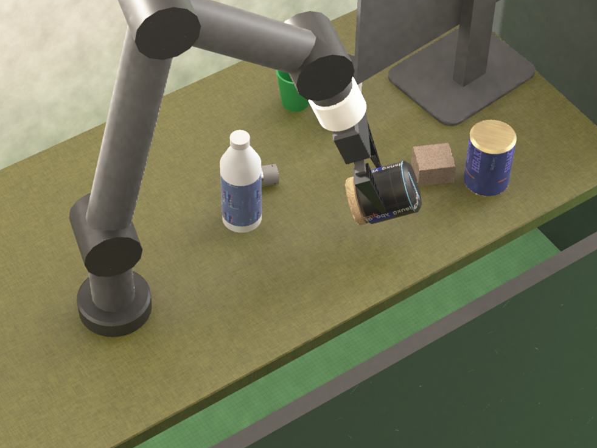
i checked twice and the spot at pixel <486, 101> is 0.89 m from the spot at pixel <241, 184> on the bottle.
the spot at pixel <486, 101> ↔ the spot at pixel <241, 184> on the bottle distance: 0.89 m
